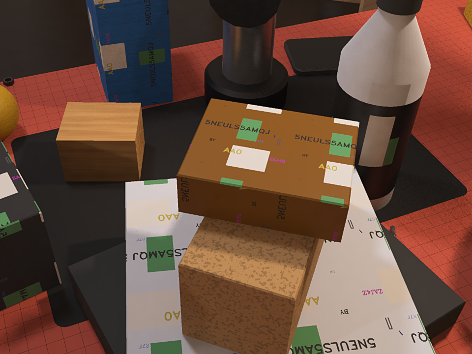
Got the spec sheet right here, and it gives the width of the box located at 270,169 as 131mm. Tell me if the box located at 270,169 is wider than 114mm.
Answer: yep
